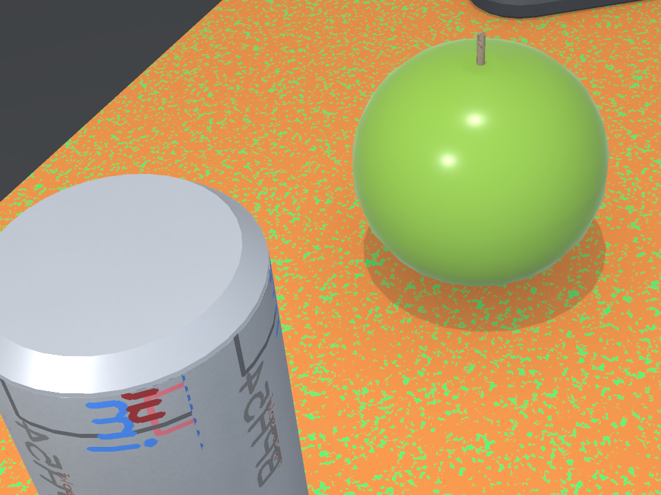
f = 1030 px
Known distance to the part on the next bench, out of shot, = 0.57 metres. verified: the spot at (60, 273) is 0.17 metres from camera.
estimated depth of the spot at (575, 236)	0.32 metres.
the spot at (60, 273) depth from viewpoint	0.17 metres.
